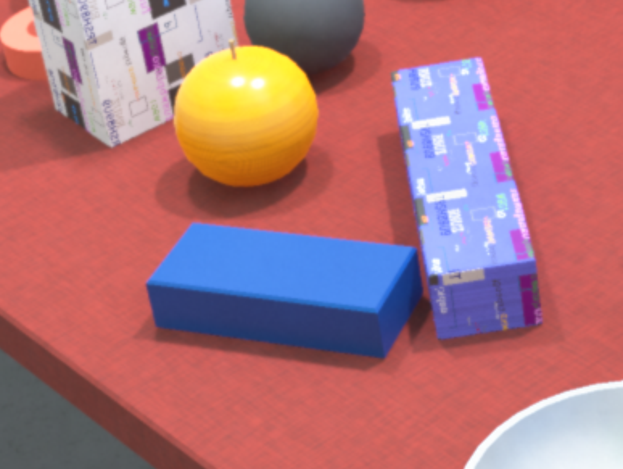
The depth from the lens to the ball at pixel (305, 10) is 104 cm.
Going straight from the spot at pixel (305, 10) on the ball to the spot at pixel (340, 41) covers 2.7 cm.
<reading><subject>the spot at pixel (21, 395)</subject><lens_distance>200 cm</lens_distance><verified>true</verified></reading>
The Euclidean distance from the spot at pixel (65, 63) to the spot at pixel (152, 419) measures 26.8 cm.
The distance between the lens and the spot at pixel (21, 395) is 200 cm.
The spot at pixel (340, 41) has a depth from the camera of 104.1 cm.
